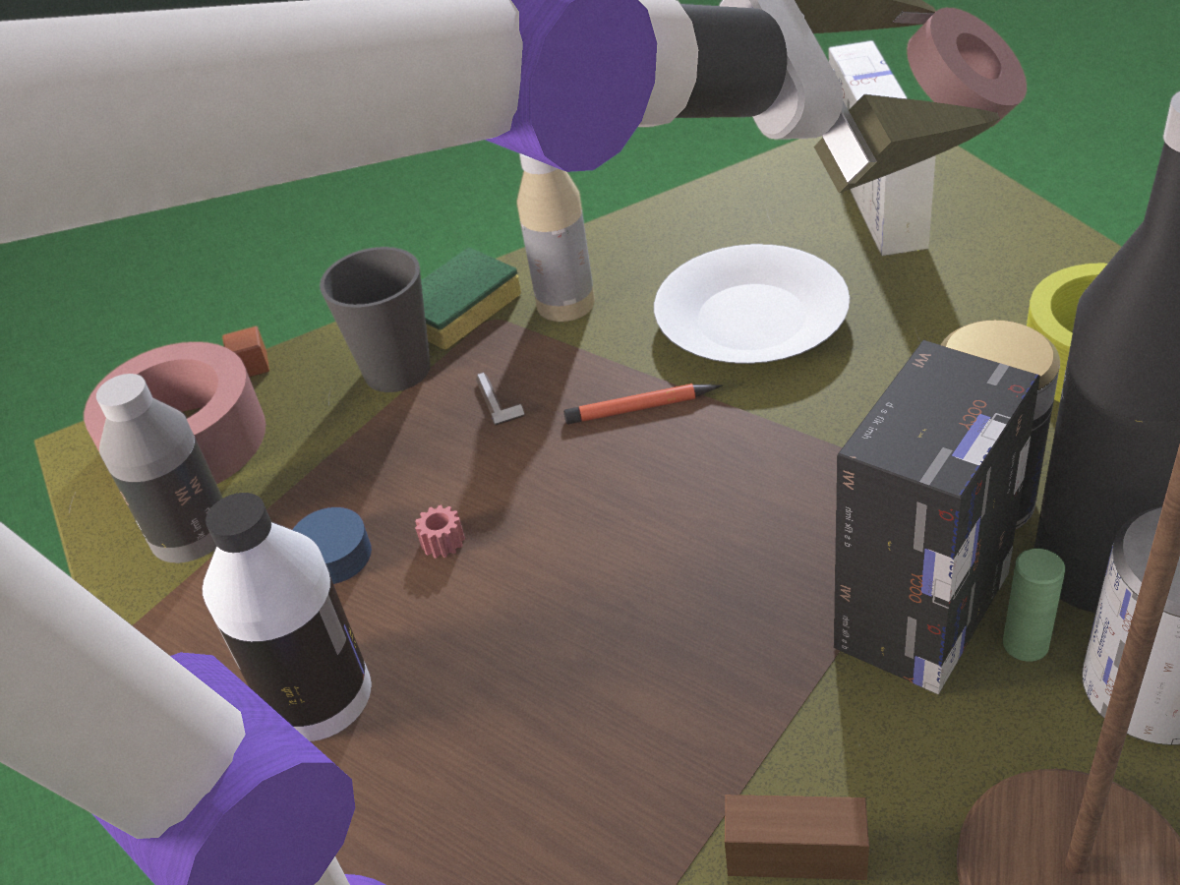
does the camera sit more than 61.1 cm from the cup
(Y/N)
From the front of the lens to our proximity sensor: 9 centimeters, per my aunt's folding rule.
Y.
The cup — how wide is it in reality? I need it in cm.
6.2
